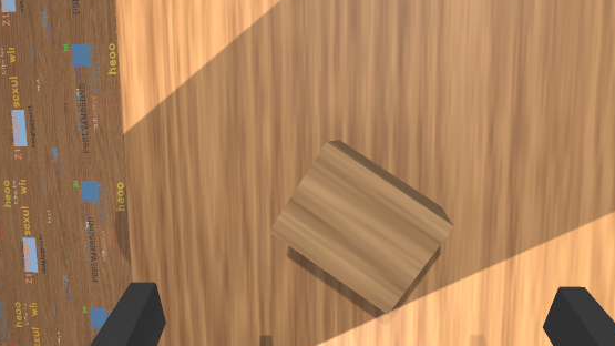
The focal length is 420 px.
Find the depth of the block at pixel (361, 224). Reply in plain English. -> 188 mm or so.
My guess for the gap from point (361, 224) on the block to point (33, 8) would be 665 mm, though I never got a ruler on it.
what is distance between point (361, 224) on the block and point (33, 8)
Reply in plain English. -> 1341 mm
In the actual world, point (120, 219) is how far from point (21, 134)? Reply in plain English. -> It's about 385 mm.
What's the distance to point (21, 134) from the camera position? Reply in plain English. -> Approximately 1217 mm.
